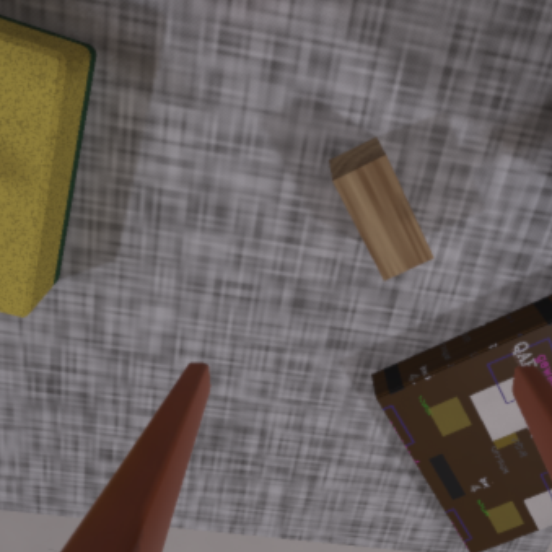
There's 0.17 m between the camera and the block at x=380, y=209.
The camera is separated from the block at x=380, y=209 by 0.17 m.
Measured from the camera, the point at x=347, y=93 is 0.177 m away.
